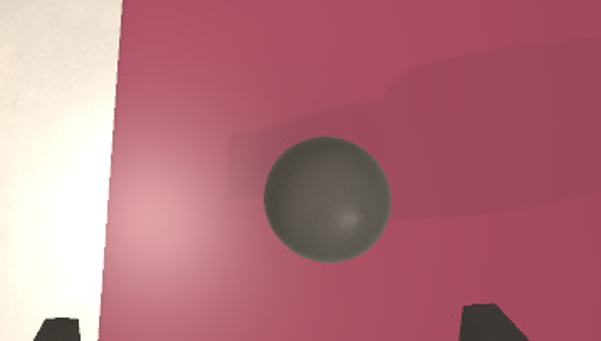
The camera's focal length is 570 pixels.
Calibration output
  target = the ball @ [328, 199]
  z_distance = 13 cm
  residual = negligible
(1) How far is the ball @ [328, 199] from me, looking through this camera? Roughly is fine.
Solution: 13 cm
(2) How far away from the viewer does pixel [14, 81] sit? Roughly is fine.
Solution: about 12 cm
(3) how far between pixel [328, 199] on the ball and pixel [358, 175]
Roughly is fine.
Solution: about 1 cm
